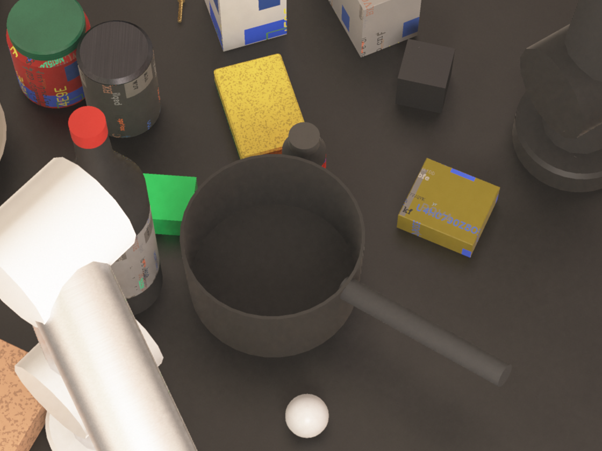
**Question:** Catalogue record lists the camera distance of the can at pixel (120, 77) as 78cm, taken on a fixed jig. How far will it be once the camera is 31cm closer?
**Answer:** 47cm.

